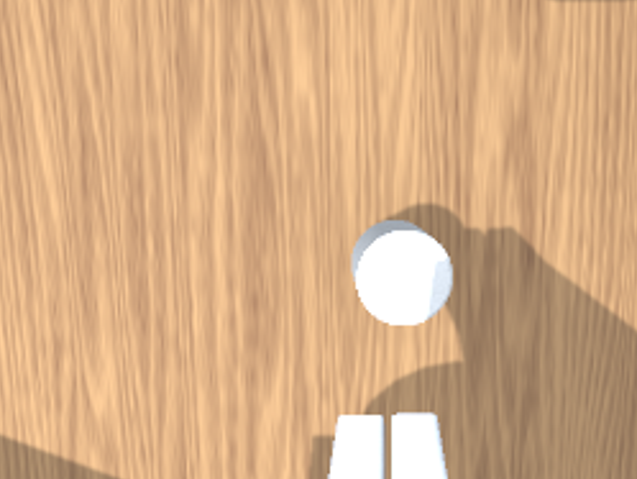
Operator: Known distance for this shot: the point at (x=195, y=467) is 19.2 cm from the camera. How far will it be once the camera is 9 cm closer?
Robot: 10.2 cm.
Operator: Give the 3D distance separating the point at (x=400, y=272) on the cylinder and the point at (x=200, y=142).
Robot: 5.7 cm.
